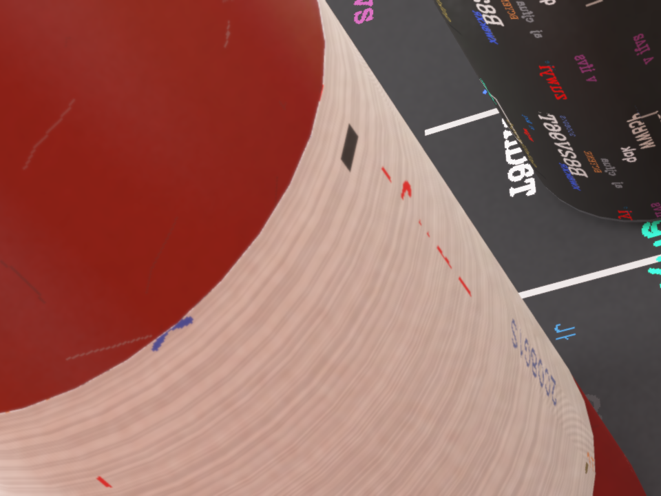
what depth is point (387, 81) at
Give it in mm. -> I'd estimate 450 mm.
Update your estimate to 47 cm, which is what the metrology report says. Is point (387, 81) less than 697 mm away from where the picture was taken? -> yes
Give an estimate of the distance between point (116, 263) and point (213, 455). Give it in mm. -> Straight line: 42 mm.
